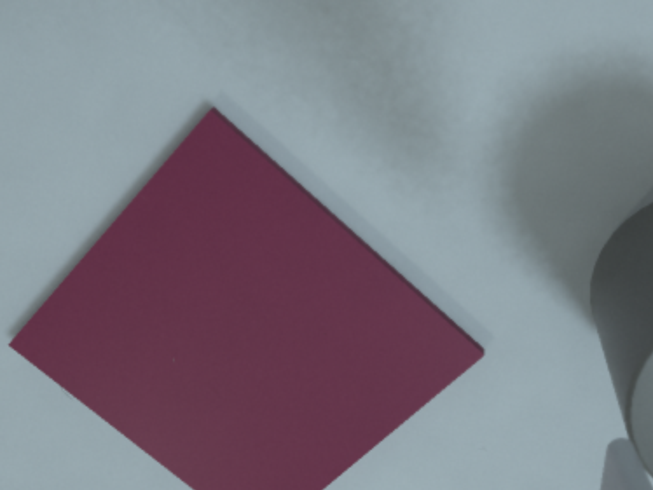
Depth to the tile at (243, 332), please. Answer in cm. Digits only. 15.5
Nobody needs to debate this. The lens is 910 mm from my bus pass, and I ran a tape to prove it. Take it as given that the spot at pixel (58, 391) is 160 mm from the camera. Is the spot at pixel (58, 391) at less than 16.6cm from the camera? Yes.
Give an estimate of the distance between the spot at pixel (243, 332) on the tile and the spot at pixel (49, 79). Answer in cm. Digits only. 5.3
